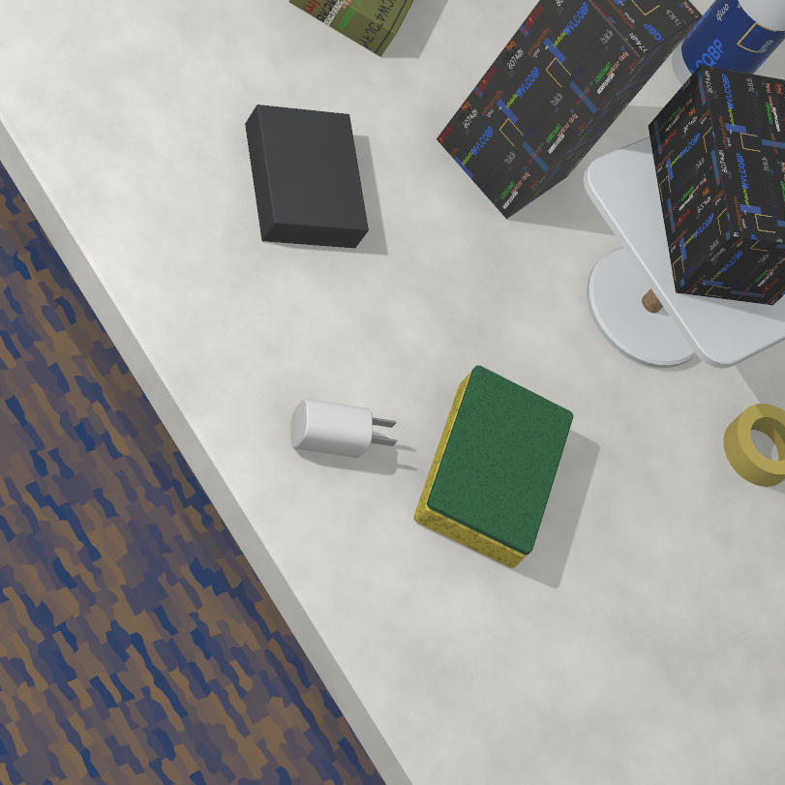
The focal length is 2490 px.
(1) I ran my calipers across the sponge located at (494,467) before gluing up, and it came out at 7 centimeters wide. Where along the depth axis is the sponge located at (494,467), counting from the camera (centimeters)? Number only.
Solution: 144
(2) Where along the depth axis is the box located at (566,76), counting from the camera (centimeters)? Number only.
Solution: 146
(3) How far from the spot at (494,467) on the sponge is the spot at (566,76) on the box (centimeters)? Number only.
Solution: 23
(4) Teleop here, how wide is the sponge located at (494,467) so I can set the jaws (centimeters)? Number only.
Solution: 7
